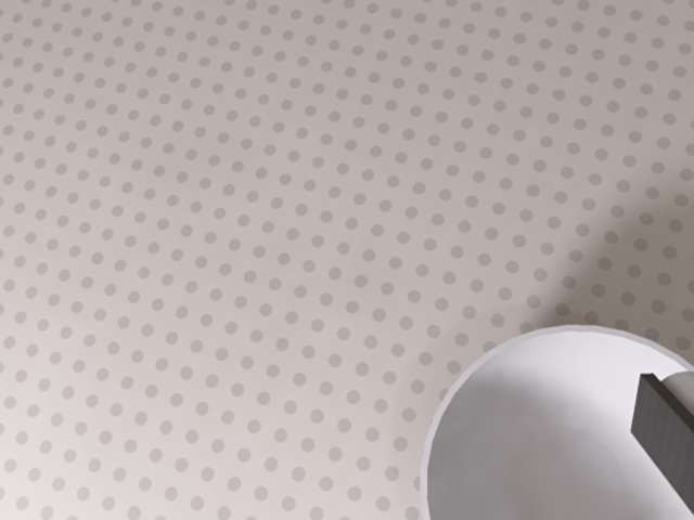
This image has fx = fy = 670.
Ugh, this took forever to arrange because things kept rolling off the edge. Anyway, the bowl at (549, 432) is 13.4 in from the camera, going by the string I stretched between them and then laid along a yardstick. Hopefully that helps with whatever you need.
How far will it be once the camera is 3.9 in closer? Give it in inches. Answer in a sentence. That comes to 9.5 in.
